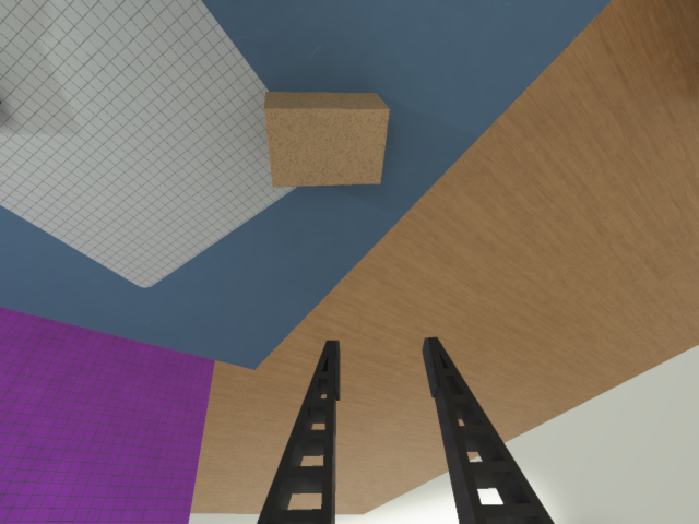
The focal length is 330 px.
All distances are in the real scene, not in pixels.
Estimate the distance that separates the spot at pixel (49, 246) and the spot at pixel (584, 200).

around 201.4 centimeters

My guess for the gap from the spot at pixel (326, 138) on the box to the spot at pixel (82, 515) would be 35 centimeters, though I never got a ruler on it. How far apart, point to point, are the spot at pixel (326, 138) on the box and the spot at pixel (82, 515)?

around 59.1 centimeters

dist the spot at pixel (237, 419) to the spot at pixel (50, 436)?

around 231.1 centimeters

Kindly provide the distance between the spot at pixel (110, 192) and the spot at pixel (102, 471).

around 44.4 centimeters

